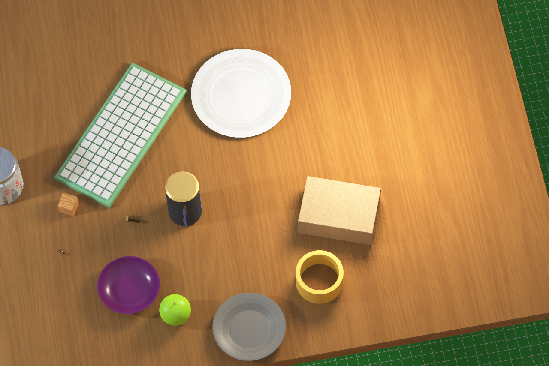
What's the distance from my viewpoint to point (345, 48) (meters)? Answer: 4.59 m
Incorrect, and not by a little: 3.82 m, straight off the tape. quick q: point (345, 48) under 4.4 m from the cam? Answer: Yep
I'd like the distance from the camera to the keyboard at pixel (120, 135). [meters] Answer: 3.74 m
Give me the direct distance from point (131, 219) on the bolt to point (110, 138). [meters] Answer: 0.15 m
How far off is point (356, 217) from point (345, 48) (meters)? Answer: 0.34 m
